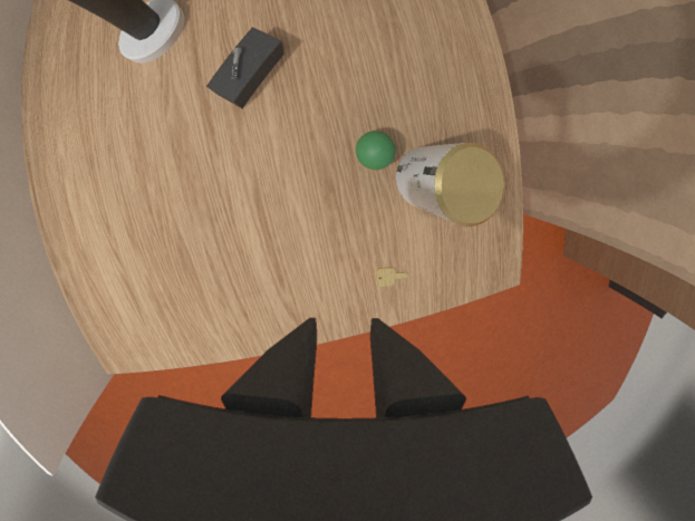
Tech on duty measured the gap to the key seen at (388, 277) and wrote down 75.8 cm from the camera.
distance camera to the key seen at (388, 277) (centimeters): 75.8
